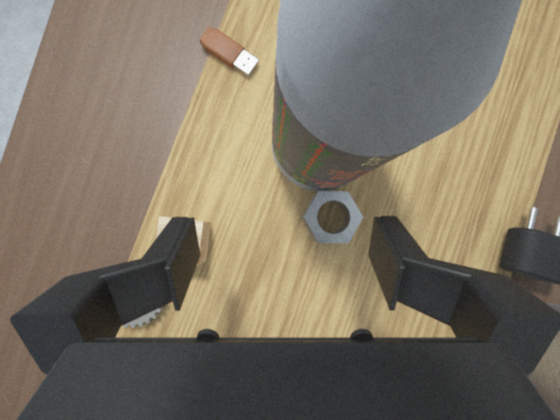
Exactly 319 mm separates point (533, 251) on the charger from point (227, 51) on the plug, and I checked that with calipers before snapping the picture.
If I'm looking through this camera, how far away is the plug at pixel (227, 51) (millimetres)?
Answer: The depth is 284 mm.
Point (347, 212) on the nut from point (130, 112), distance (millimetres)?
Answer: 219 mm
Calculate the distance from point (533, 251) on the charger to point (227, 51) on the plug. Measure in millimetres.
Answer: It's 319 mm, as stated.
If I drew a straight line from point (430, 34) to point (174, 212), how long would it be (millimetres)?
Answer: 247 mm
